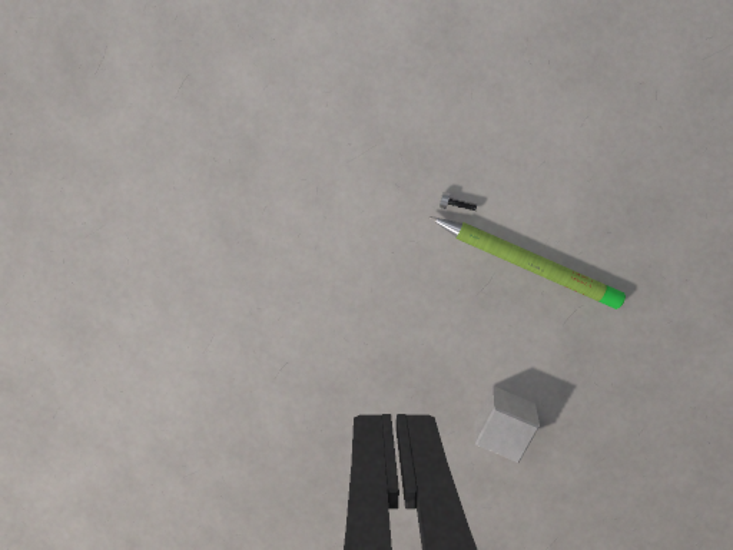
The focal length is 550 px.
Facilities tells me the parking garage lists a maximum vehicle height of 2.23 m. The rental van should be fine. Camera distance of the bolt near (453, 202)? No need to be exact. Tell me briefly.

Estimated at 0.38 m.

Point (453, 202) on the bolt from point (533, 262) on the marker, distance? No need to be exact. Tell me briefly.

About 0.07 m.

